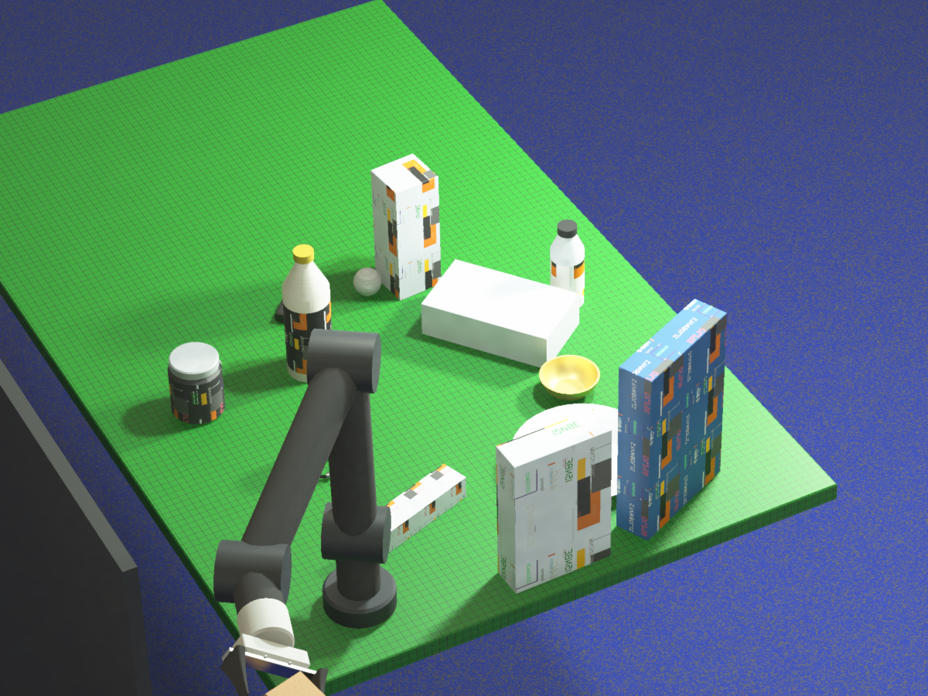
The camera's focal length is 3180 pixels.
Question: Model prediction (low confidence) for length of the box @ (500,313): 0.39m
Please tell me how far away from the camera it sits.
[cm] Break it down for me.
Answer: Real size ≈ 22.1 cm
Opposite edges: (428, 294), (571, 333)
Size in the image = √((571 - 428)² + (333 - 294)²) = 148 px
Depth = focal length · real size / size in the image = 3180 · 22.1 / 148 = 474.9 cm
